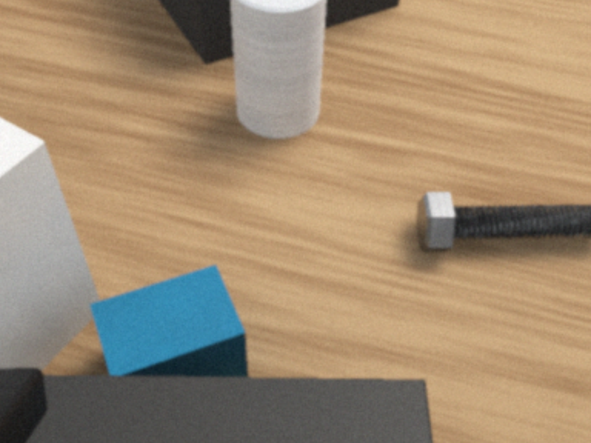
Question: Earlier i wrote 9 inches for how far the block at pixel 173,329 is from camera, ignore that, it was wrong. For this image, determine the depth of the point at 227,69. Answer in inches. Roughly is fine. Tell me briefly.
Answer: 12 inches from the camera.

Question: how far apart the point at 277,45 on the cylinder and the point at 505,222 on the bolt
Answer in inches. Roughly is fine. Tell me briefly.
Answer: About 4 inches, straight-line.

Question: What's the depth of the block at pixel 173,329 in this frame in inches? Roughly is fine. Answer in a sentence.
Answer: It's 8 inches away.

